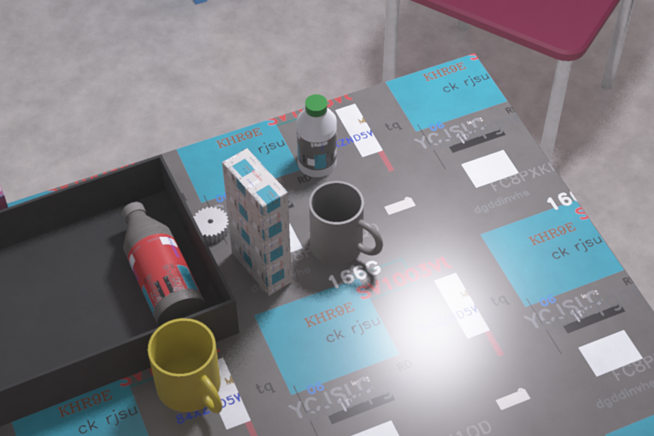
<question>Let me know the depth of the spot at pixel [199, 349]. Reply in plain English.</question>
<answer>About 1.59 m from the camera.</answer>
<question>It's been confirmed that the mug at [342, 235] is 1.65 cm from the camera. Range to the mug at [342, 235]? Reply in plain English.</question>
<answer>1.65 cm can't be right. It looks like about 1.65 m.</answer>
